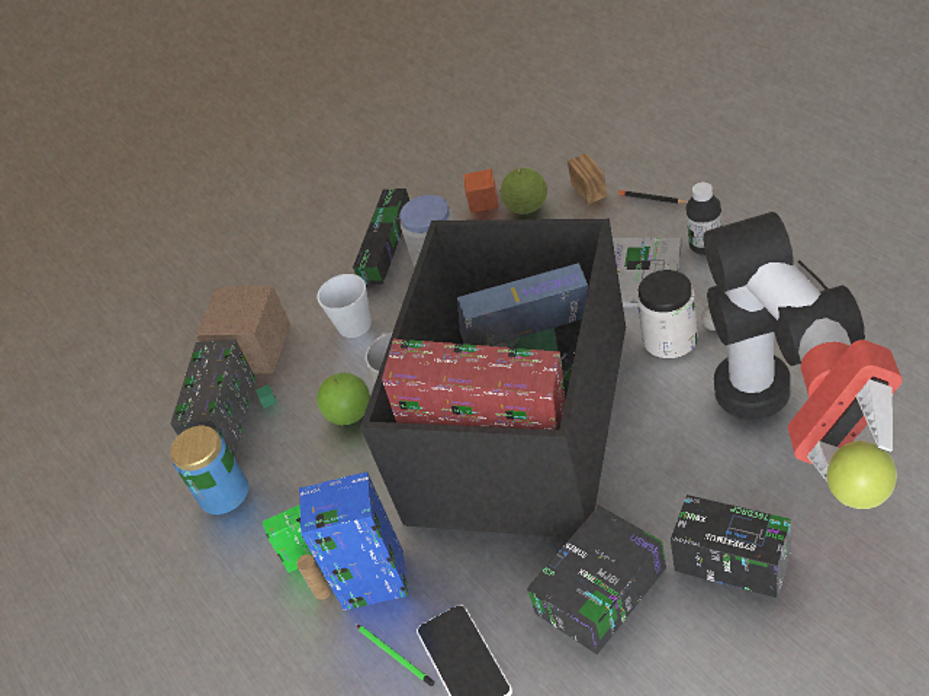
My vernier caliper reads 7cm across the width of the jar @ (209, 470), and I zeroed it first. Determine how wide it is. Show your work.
Real size = 7.0 cm (your figure)
So the width is 7.0 cm.
